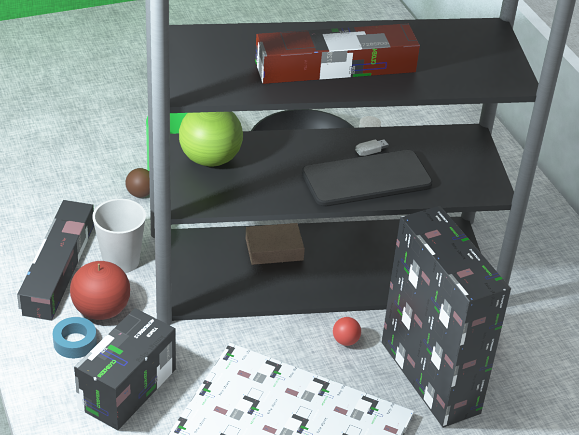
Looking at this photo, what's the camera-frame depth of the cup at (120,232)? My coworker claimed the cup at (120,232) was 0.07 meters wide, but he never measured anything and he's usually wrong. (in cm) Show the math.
Physical span ≈ 6.1 cm
Edge pixels: (96, 231), (142, 238)
Span in the image = sqrt((142 - 96)^2 + (238 - 231)^2) = 47 px
Focal length ≈ 1250 px
Depth = focal length * physical span / span in the image = 1250 * 6.1 / 47 = 162.2 cm
